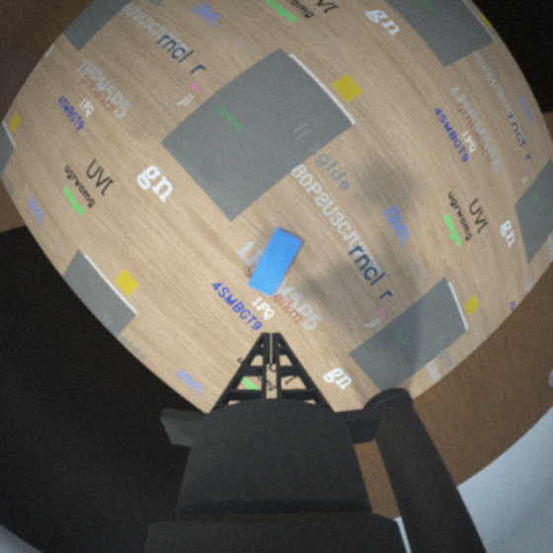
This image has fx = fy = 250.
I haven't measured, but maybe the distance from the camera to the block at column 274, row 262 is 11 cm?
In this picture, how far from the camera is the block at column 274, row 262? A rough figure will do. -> 26 cm
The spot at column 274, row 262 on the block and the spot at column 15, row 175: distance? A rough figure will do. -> 43 cm
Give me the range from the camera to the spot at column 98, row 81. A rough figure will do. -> 20 cm
